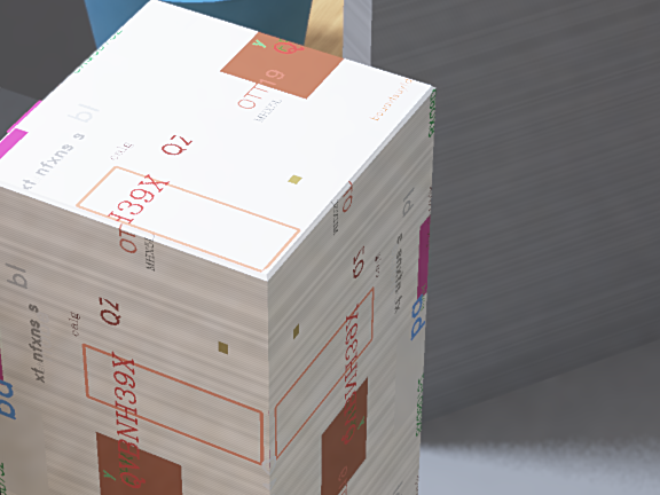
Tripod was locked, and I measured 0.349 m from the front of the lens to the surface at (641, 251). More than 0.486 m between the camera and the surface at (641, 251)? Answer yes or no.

no

